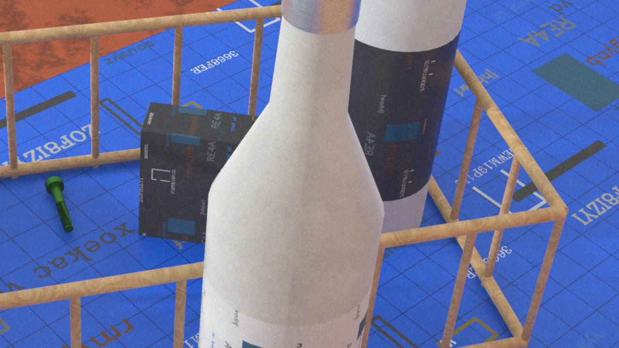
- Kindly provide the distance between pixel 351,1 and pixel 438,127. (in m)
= 0.309
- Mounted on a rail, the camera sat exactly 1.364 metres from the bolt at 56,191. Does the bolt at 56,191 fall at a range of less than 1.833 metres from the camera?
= Yes
